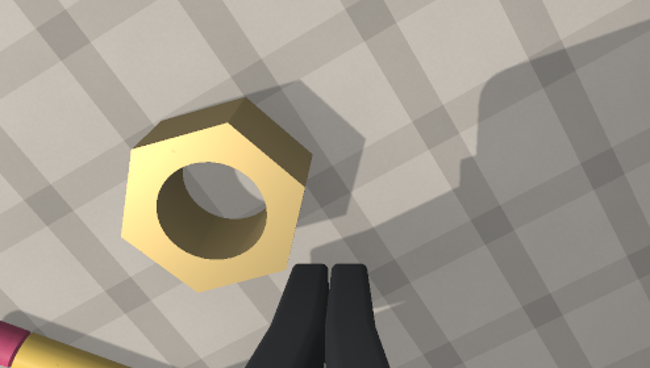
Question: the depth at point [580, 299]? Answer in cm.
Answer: around 16.7 centimetres

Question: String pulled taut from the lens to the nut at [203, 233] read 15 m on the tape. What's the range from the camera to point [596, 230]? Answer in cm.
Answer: around 15.8 centimetres

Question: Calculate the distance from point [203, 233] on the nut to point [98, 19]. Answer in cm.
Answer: around 5.7 centimetres

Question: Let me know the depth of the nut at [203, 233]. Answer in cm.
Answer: It looks closer to 15.4 centimetres, so I'd double-check that 15 m.

